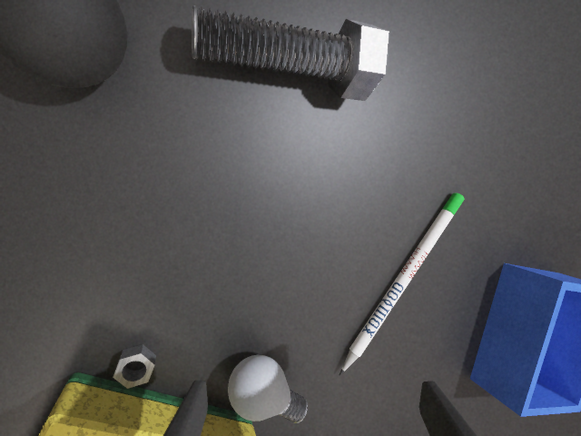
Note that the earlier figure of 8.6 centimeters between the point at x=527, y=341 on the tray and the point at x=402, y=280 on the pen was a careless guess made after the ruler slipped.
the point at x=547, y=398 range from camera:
22.9 centimeters
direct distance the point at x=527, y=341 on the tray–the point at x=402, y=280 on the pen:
10.1 centimeters
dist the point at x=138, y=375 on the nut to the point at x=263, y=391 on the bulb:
6.3 centimeters
